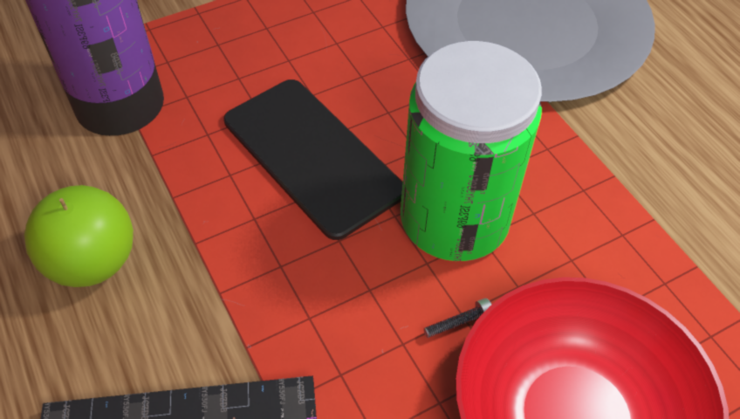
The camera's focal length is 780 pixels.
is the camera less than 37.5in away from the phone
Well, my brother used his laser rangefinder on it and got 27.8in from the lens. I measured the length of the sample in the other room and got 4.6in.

yes

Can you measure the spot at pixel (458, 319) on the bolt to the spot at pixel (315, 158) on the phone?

8in

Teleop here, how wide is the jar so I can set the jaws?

3.5in

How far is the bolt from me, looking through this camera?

24in

